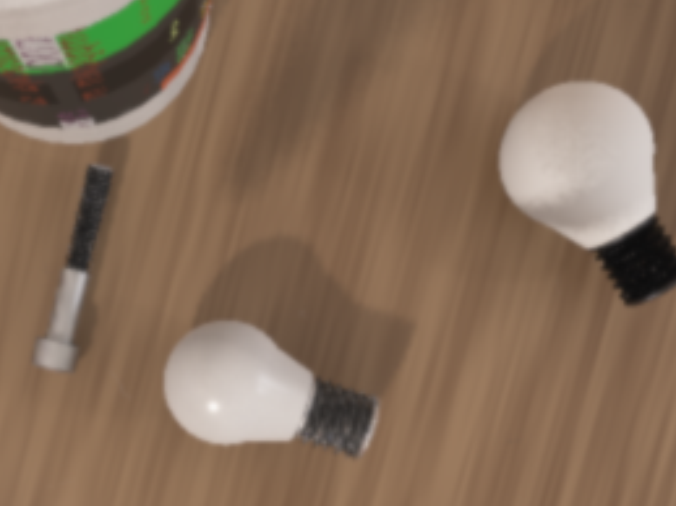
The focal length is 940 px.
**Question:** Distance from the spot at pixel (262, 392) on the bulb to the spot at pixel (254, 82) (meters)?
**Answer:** 0.066 m

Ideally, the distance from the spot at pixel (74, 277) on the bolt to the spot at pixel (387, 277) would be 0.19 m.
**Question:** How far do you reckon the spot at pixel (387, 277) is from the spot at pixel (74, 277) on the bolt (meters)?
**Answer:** 0.065 m

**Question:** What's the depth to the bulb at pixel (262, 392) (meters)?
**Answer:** 0.172 m

